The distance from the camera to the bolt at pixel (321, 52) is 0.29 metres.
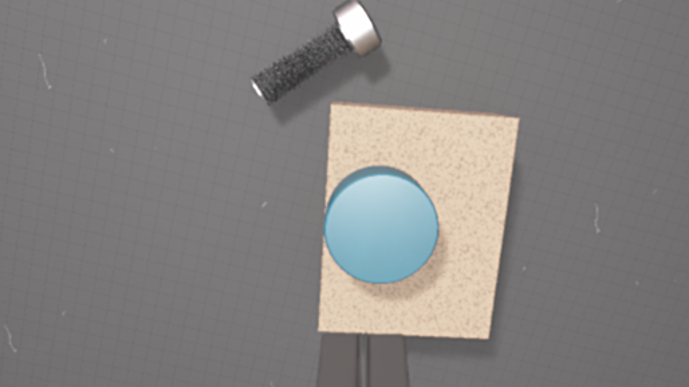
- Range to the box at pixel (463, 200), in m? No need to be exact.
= 0.28
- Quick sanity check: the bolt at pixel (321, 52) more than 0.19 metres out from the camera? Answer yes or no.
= yes
